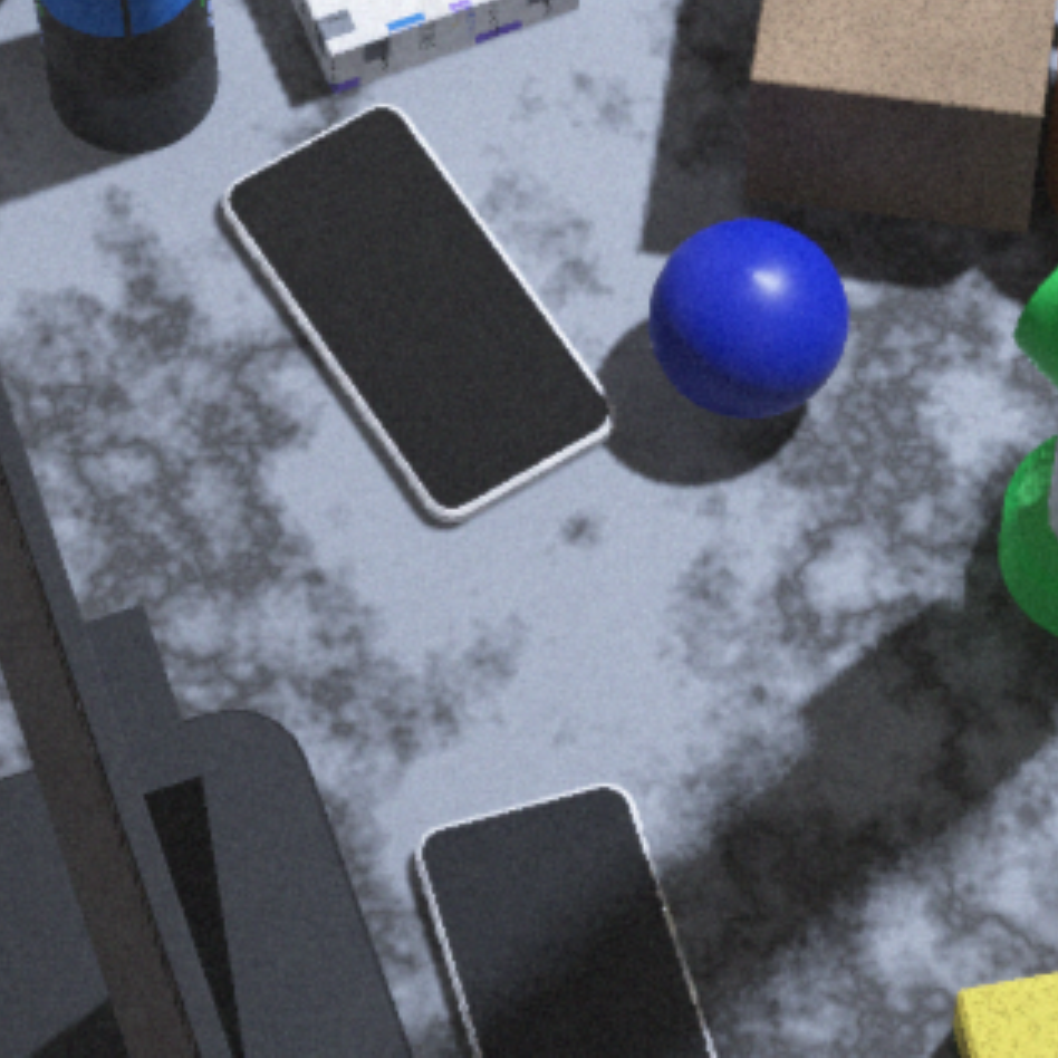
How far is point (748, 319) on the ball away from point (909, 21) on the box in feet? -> 0.4 ft.
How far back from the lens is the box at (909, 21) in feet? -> 6.4 ft.
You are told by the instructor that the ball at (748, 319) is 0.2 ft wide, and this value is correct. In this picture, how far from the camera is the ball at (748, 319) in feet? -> 6 ft.
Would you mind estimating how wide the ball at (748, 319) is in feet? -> 0.2 ft.
